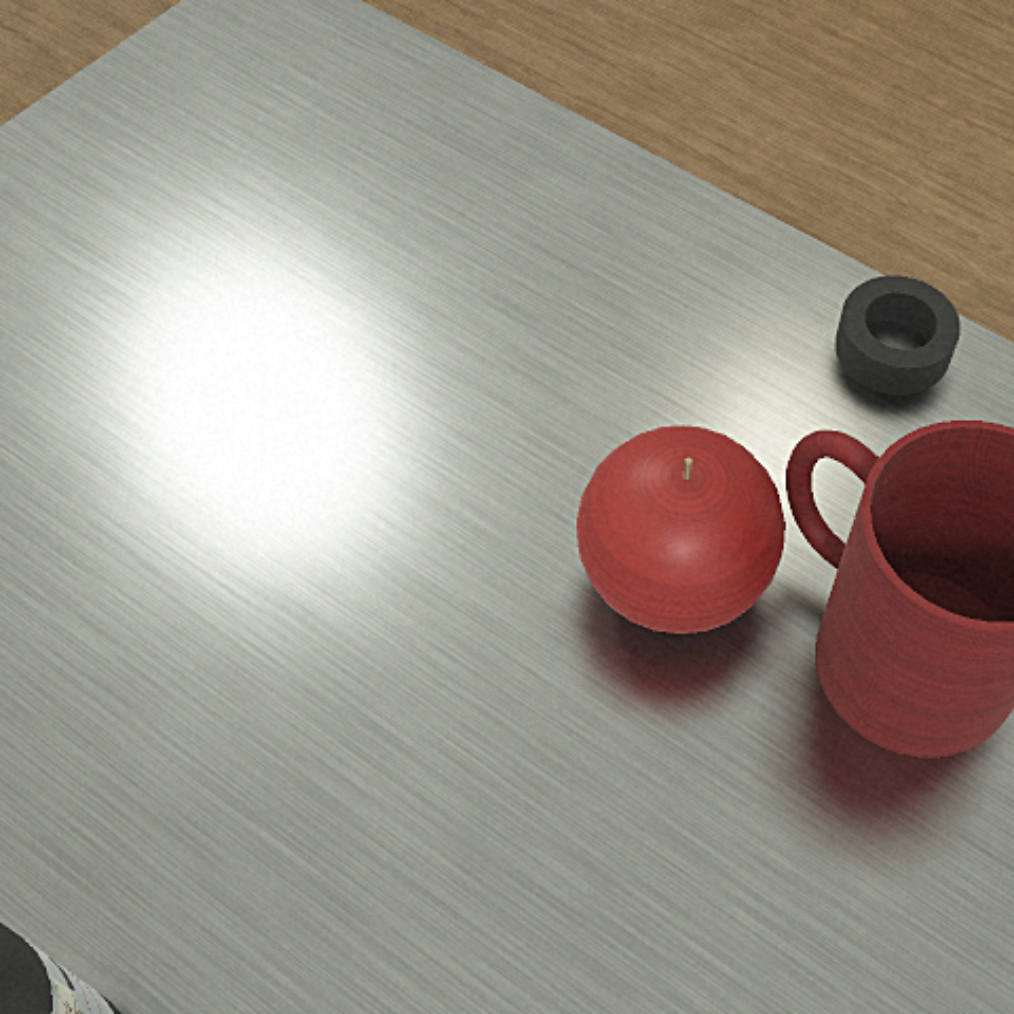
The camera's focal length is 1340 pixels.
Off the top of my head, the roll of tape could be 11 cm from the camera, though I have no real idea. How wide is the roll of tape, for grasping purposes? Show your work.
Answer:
Distance ≈ 58.3 cm
Endpoints: (839, 321), (954, 349)
Apparent size = √((954 − 839)² + (349 − 321)²) = 118 px
Physical size = distance × apparent size / focal length = 58.3 × 118 / 1340 = 5.1 cm
